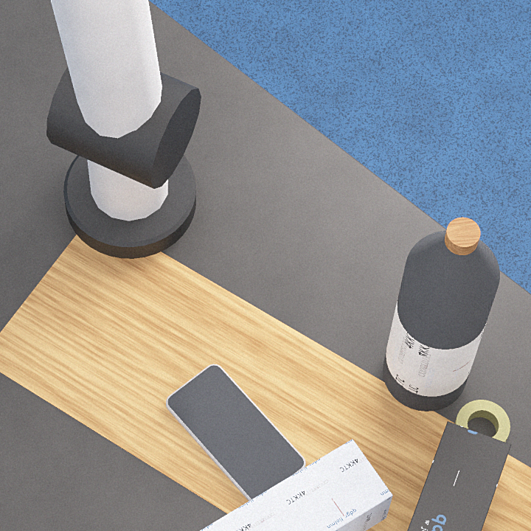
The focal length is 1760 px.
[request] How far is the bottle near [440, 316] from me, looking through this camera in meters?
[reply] 1.62 meters
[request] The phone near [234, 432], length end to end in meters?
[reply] 0.14 meters
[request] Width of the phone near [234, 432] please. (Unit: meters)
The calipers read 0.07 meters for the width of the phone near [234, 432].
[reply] 0.07 meters
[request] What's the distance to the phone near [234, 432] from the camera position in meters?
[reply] 1.73 meters
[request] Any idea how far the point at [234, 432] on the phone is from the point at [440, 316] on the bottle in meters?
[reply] 0.28 meters
